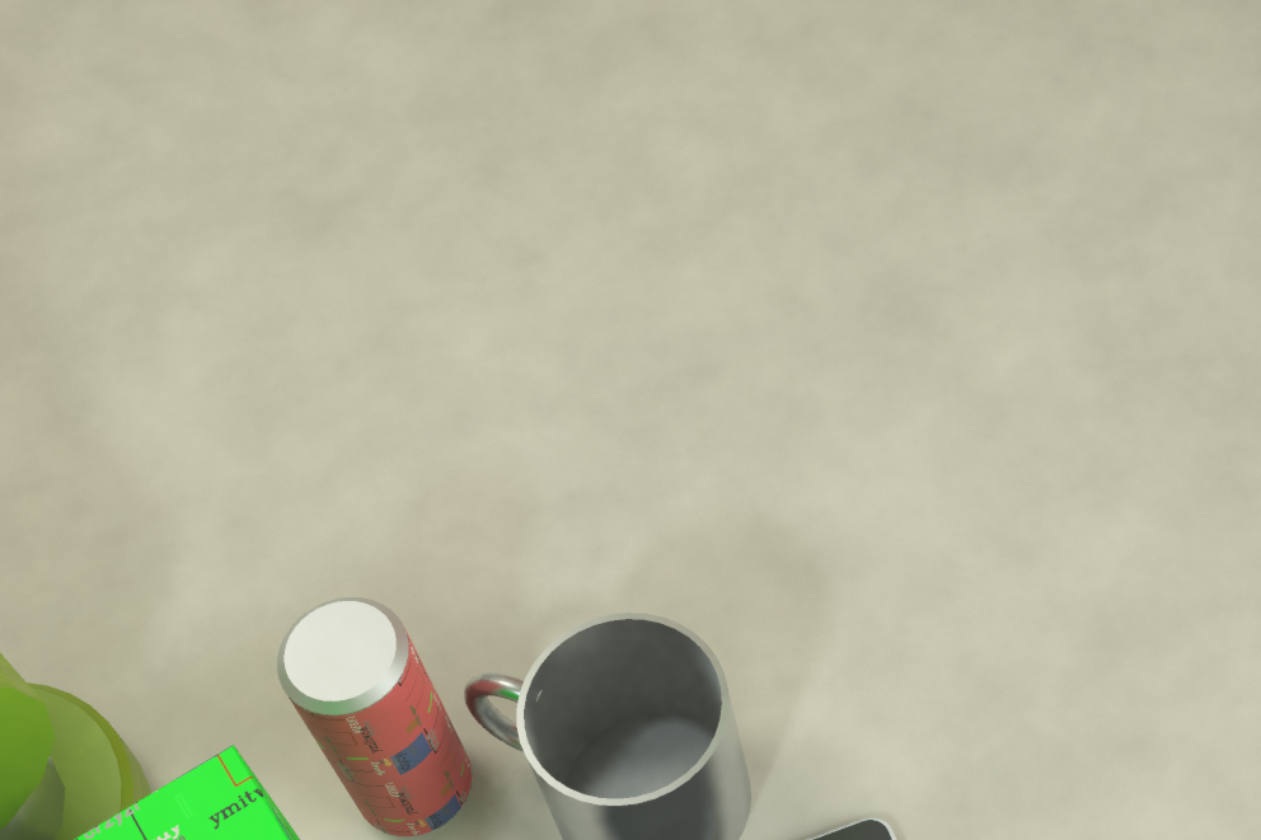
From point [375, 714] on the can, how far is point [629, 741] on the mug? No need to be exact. ~15 cm
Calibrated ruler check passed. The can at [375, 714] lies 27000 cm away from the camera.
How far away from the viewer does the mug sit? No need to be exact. ~100 cm
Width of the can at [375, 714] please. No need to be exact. ~5 cm
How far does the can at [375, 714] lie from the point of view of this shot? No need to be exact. It looks closer to 88 cm, so I'd double-check that 27000 cm.
